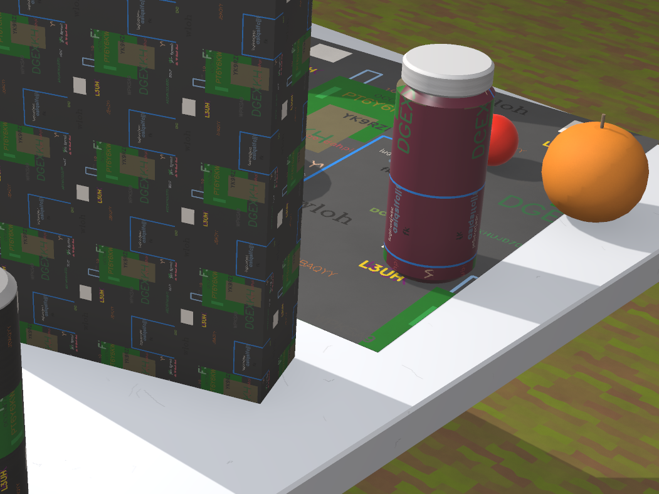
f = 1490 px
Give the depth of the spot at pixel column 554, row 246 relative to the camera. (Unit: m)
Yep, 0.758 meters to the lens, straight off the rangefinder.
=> 0.758 meters.
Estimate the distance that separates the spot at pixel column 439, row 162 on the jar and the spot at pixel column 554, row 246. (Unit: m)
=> ~0.107 meters.
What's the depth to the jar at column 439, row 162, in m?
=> ~0.681 meters.
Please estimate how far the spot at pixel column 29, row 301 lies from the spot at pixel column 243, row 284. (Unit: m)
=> ~0.105 meters.
